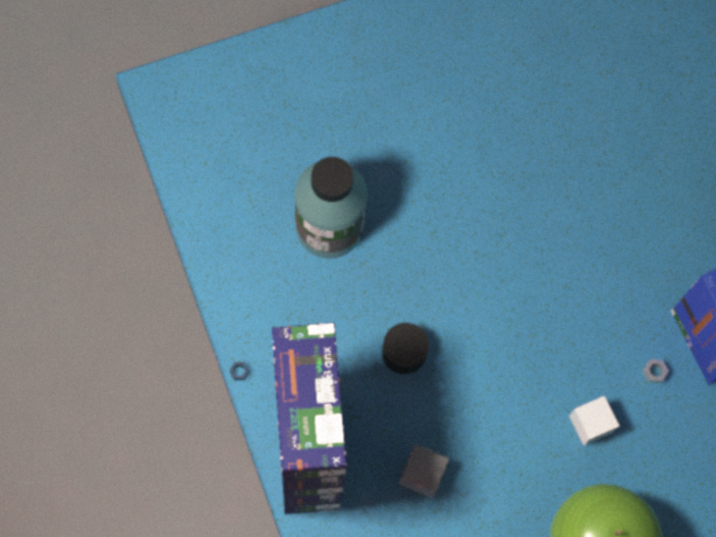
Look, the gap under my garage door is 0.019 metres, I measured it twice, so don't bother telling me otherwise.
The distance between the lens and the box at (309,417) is 0.941 metres.
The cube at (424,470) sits 1.092 metres from the camera.
